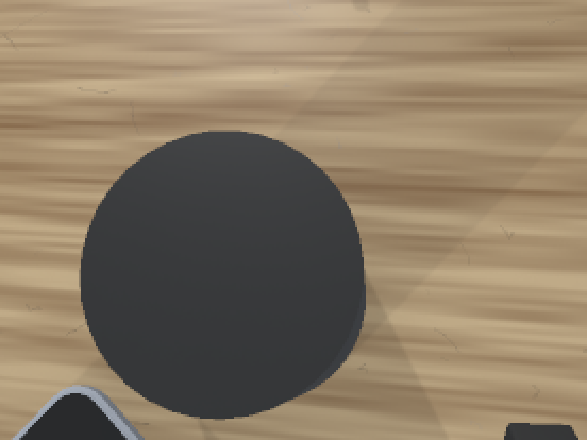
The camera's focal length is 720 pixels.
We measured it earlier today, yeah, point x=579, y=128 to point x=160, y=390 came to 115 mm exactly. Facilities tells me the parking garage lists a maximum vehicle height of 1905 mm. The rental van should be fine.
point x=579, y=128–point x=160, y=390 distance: 115 mm
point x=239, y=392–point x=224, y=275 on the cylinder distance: 19 mm
